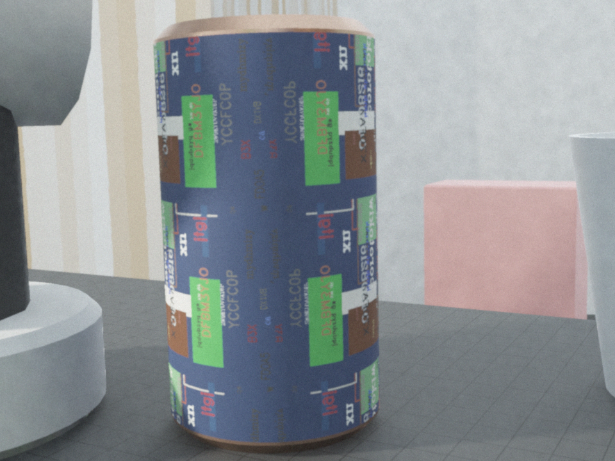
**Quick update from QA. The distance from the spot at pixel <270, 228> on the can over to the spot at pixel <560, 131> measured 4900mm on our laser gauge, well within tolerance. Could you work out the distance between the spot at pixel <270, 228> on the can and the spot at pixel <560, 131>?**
It's 4900mm.

